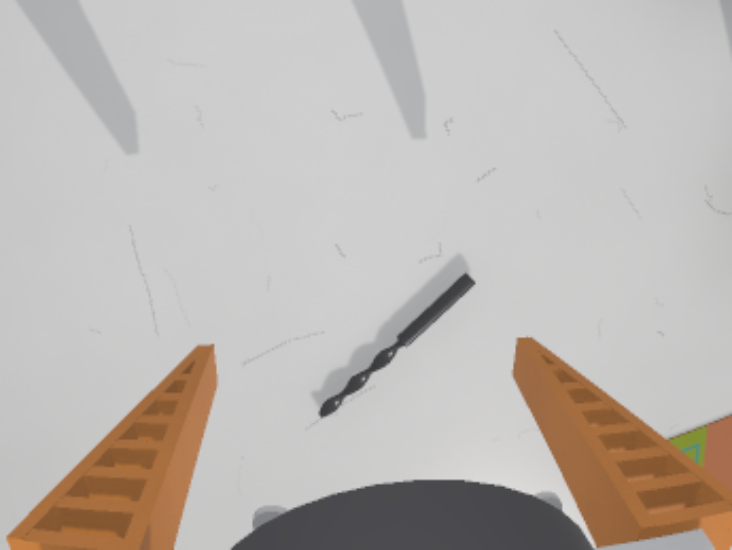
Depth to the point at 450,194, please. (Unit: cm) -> Approx. 17.4 centimeters.
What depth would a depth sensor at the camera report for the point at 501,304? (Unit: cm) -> Approx. 18.7 centimeters.
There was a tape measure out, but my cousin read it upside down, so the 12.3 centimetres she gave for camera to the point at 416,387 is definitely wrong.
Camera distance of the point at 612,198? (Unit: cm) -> Approx. 17.8 centimeters.
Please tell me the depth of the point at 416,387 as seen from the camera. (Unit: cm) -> Approx. 19.4 centimeters.
